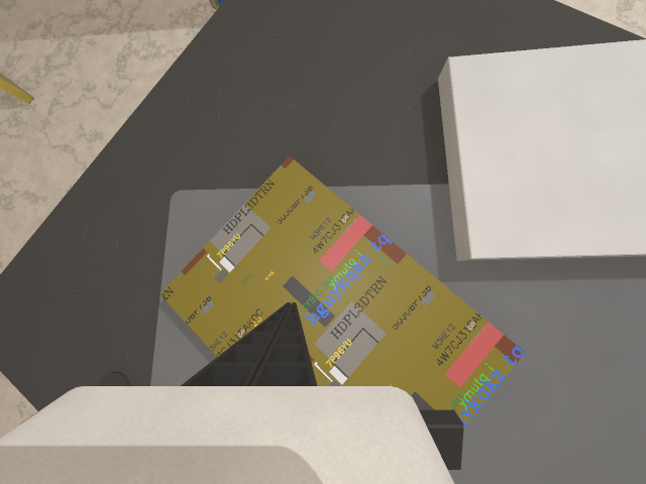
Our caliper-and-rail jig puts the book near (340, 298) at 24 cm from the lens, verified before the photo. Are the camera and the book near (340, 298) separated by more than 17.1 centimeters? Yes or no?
Yes
